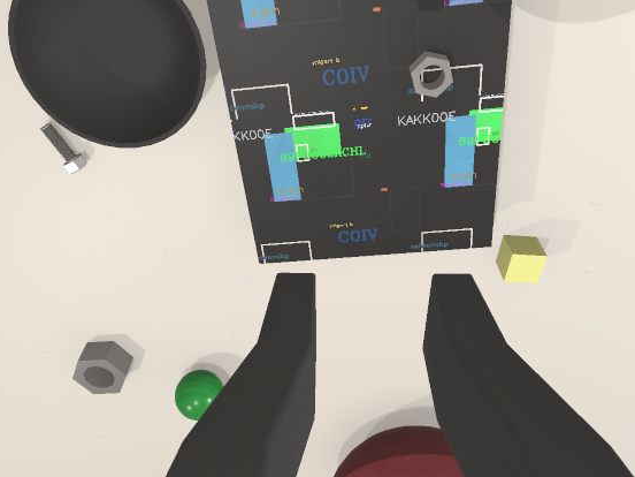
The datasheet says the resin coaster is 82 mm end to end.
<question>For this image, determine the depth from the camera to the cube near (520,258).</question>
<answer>368 mm or so.</answer>
